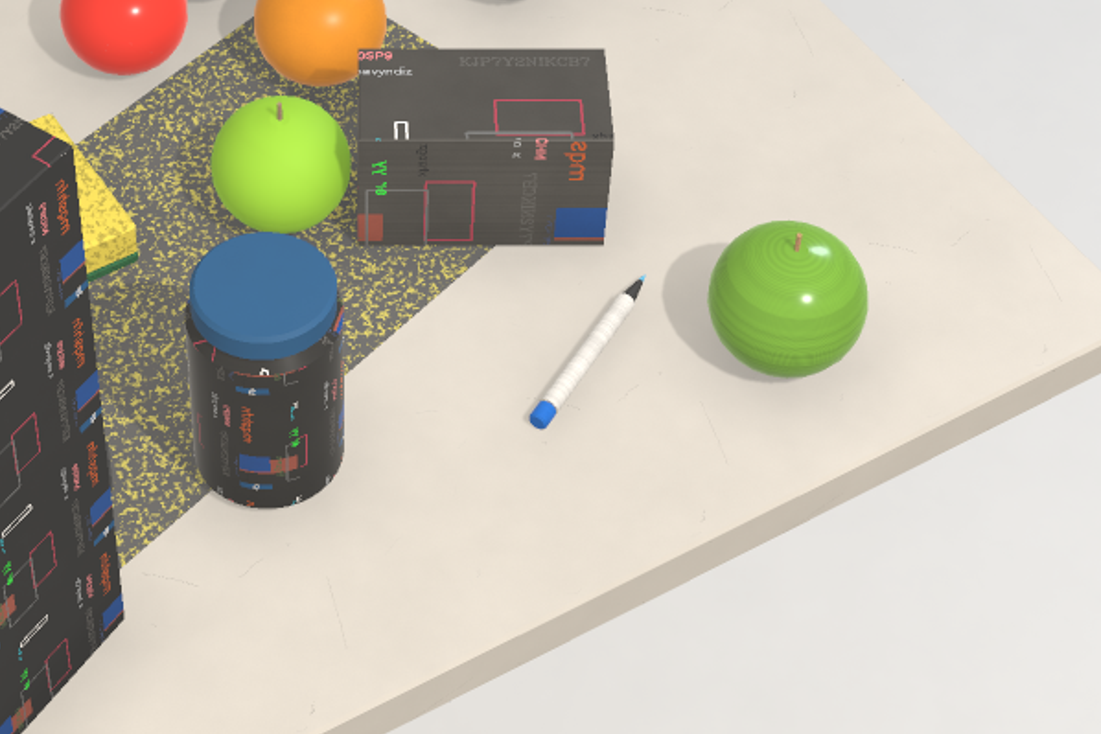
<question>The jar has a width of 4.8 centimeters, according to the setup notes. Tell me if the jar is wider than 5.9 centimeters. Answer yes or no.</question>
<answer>no</answer>
